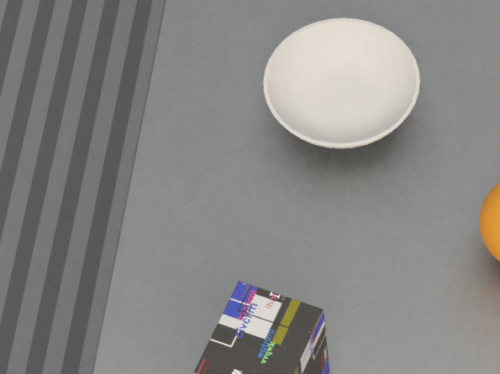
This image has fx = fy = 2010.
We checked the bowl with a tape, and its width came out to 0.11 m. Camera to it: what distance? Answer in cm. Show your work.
Actual size = 11.0 cm (your figure)
Endpoints: (264, 83), (419, 83)
Size in pixels = 419 - 264 = 155 px
Depth = focal length * actual size / size in pixels = 2010 * 11.0 / 155 = 142.6 cm
